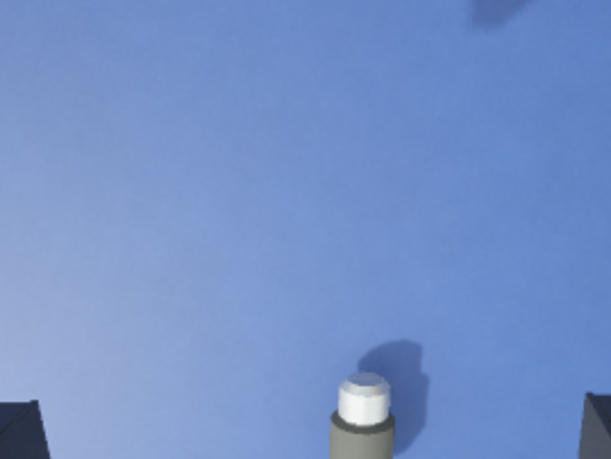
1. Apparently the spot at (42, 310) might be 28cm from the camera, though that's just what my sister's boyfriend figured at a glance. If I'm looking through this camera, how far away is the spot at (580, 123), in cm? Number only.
22.5
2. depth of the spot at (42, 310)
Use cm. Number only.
24.2
